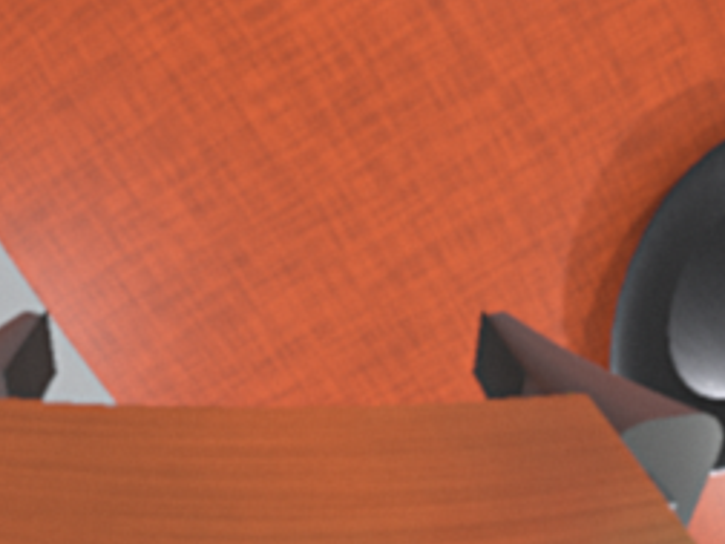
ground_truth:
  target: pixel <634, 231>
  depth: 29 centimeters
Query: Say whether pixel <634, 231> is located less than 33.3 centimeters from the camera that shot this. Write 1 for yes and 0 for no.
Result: 1
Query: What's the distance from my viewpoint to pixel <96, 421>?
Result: 5.2 centimeters
